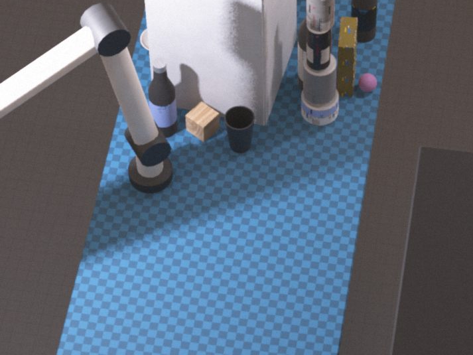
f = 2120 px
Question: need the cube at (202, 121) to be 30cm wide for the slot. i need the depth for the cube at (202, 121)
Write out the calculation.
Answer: Real size: about 7.3 cm
Edge pixels: (190, 132), (214, 110)
Apparent size = sqrt((214 - 190)^2 + (132 - 110)^2) = 33 px
Distance from the camera = focal length * real size / apparent size = 2120 * 7.3 / 33 = 469.0 cm
